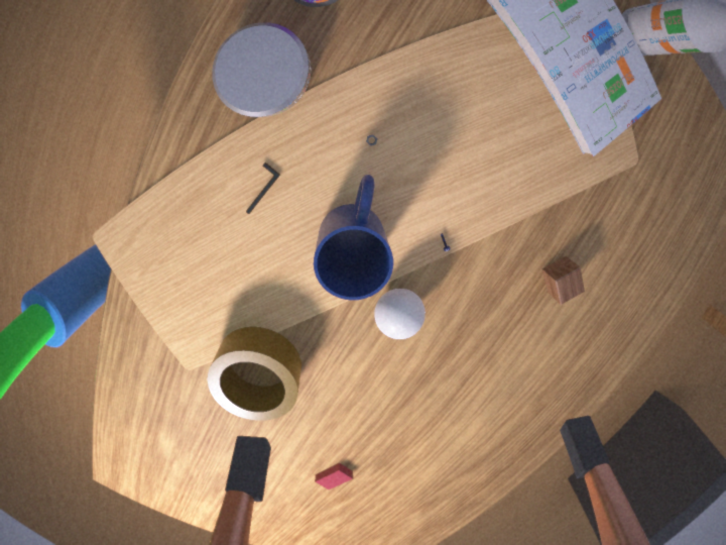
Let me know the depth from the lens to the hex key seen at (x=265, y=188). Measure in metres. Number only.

0.34

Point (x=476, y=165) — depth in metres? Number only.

0.345

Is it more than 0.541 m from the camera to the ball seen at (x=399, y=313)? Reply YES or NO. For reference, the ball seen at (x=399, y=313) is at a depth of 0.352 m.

NO

